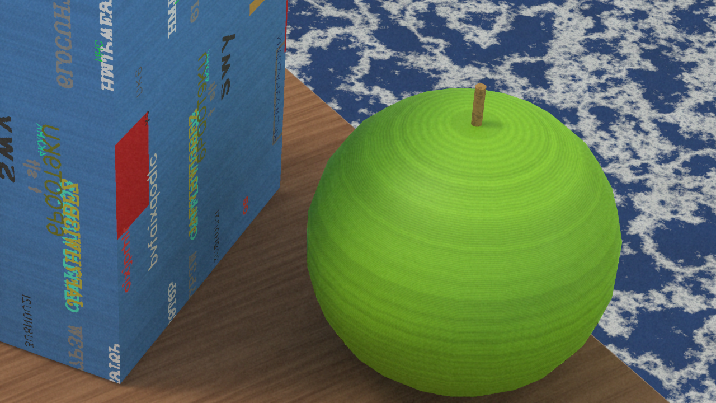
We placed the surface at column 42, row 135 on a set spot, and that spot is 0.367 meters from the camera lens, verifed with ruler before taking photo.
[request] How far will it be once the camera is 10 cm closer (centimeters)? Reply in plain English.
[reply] That would be 26.7 cm.
